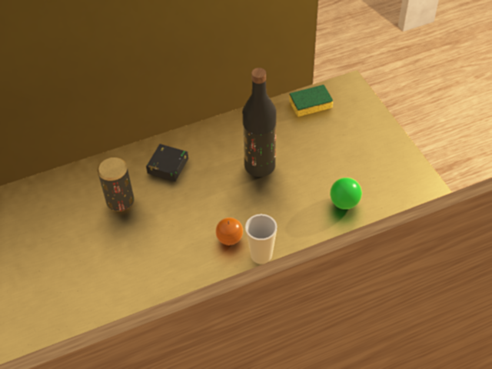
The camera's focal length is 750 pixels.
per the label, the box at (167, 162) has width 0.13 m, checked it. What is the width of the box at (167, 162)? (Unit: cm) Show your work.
Physical size = 13.0 cm (as stated)
No estimate is needed, so the answer is 13.0 cm.
